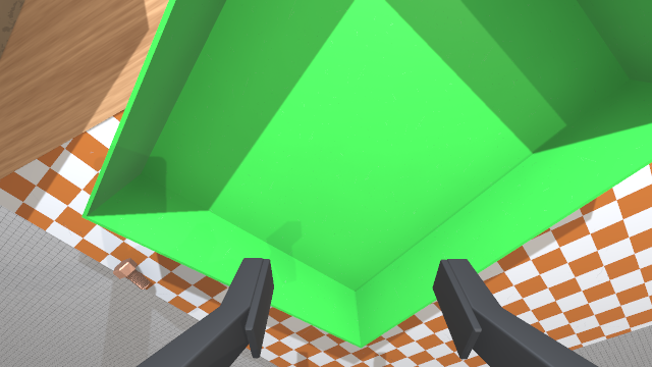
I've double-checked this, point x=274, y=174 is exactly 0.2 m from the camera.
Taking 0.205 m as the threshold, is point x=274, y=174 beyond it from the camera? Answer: No.
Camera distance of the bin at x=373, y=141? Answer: 0.186 m.
